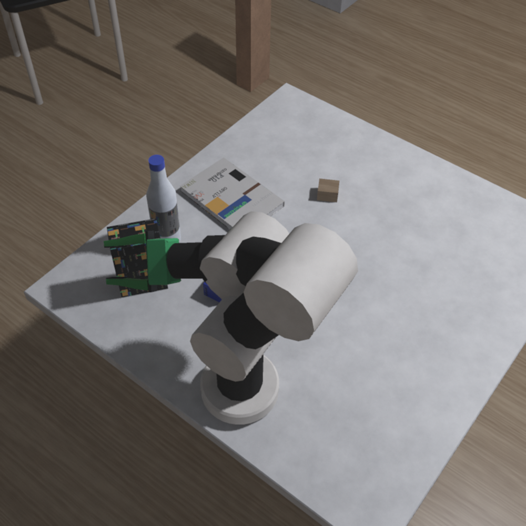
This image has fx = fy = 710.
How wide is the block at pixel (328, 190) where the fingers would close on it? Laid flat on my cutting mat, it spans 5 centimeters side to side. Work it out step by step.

Physical size ~ 5.0 cm, as given
So the width is 5.0 cm.
